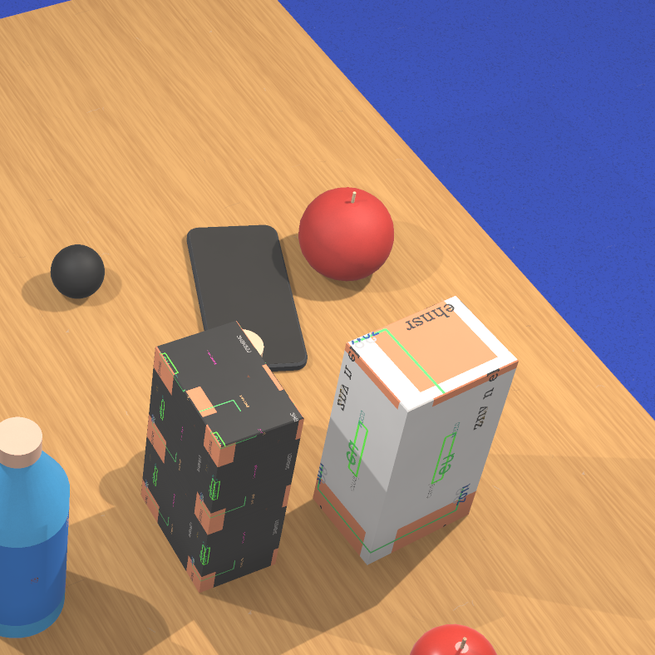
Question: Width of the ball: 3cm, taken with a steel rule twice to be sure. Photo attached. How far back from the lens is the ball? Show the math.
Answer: Real size ≈ 3.0 cm (from the question)
Endpoints: (58, 252), (96, 290)
Apparent size = √((96 - 58)² + (290 - 252)²) = 54 px
Focal length ≈ 1750 px
Distance from the camera = focal length · real size / apparent size = 1750 · 3.0 / 54 = 97.2 cm
